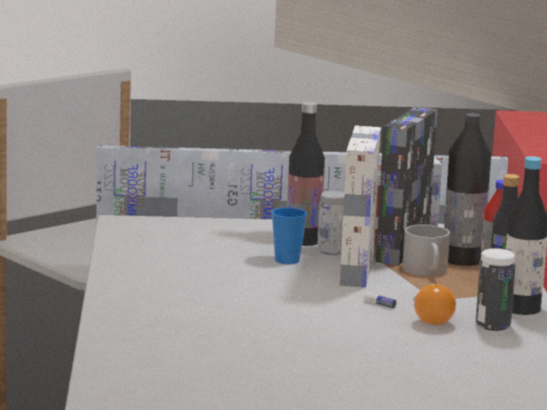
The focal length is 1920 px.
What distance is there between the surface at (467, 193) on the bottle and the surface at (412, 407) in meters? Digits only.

0.82

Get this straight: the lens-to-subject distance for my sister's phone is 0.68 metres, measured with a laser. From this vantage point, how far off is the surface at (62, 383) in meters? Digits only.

5.11

